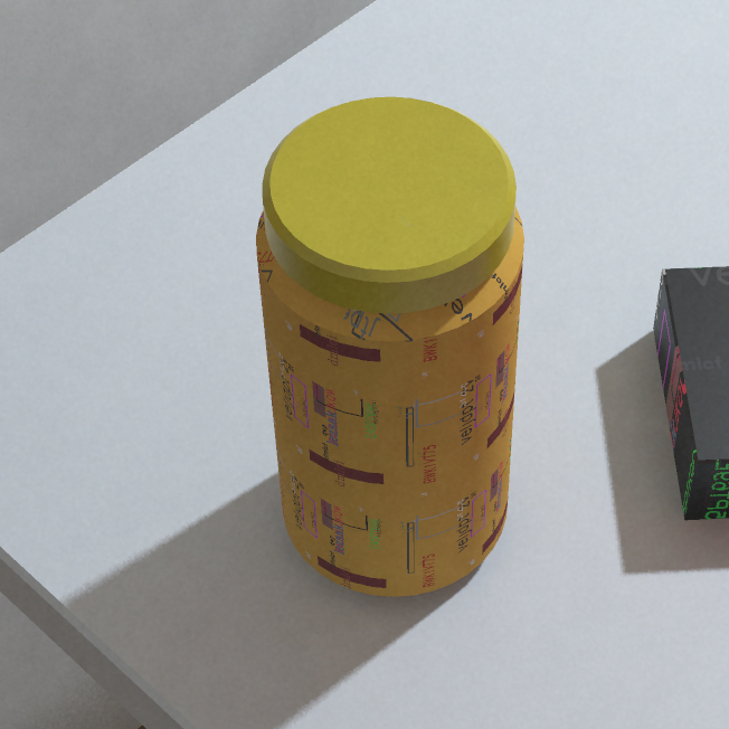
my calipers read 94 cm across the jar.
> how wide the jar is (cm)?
It looks closer to 6.3 cm, so I'd double-check that 94 cm.
